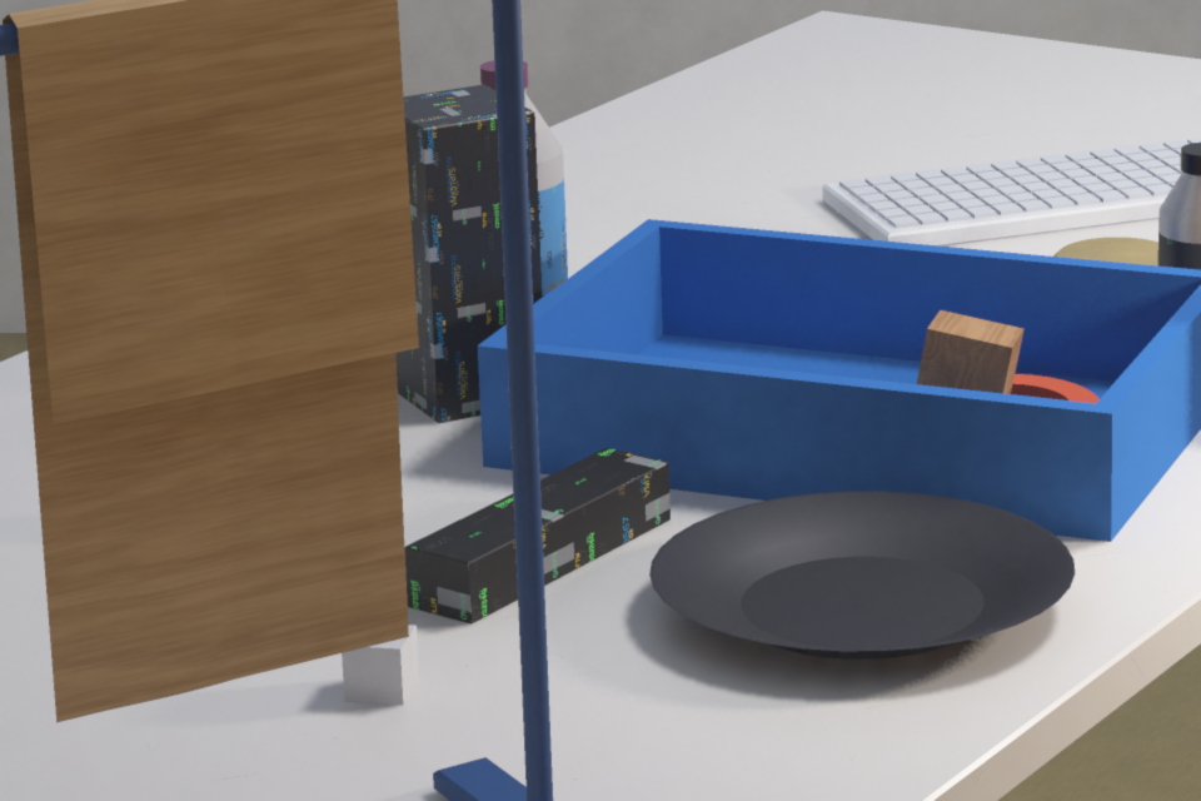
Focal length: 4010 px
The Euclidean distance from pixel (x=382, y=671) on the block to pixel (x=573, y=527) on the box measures 0.2 m.
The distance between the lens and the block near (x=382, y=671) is 2.03 m.
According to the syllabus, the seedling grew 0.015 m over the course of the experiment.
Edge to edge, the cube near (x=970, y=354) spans 0.05 m.
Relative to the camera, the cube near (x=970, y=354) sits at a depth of 2.29 m.
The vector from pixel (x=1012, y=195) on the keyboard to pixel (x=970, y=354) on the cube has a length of 0.49 m.
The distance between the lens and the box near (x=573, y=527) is 2.18 m.
